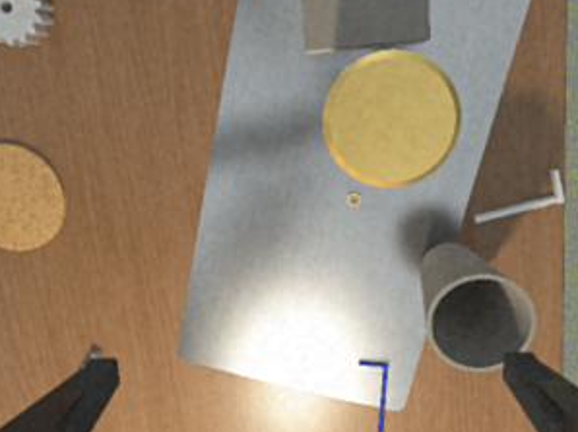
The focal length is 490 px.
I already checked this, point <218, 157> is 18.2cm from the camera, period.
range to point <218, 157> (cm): 18.2
